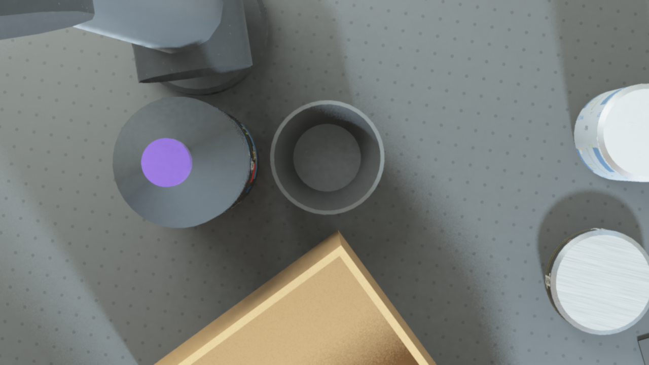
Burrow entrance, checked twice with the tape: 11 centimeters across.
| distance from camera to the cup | 121 centimeters |
